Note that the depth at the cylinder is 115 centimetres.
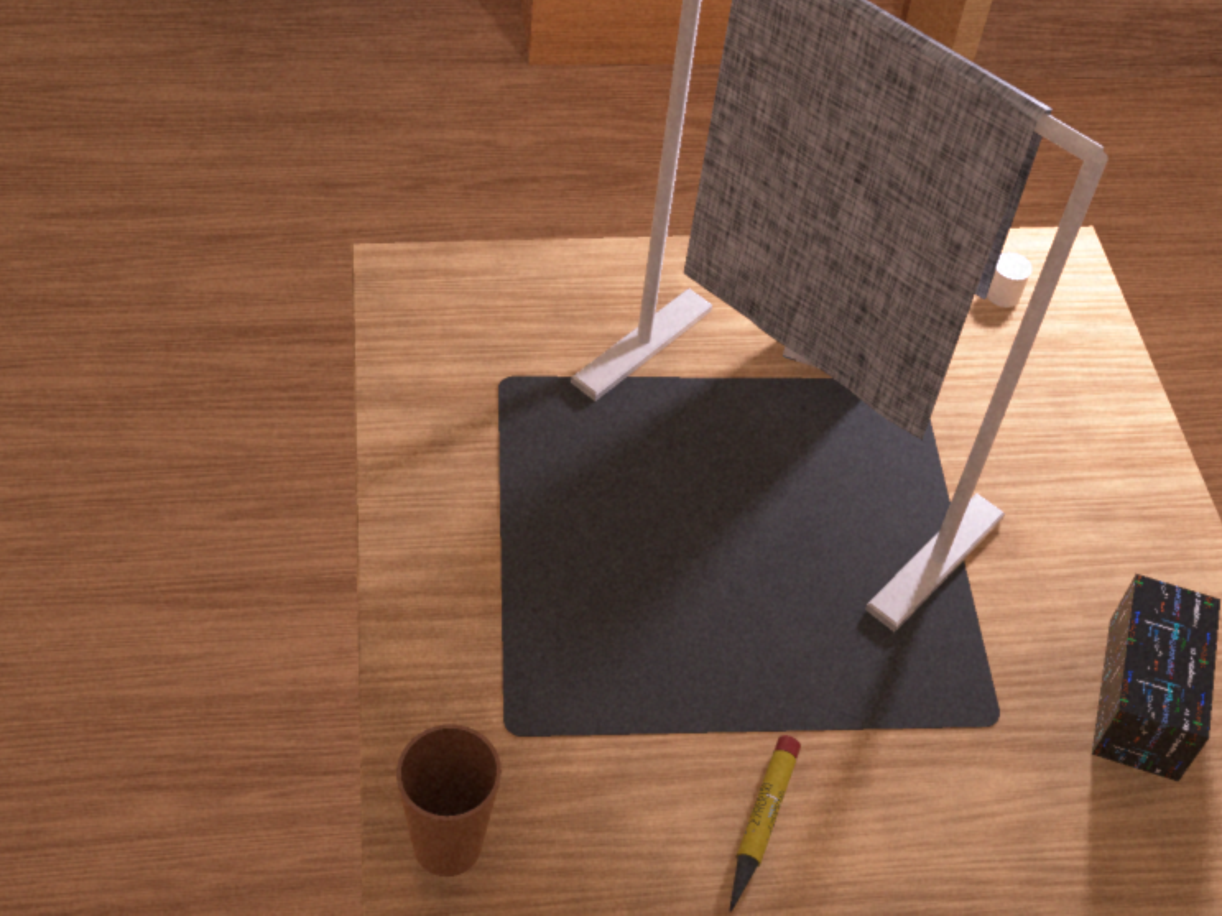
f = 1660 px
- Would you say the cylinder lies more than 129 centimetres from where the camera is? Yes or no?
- no
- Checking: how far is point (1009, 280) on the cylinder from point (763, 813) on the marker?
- roughly 44 centimetres
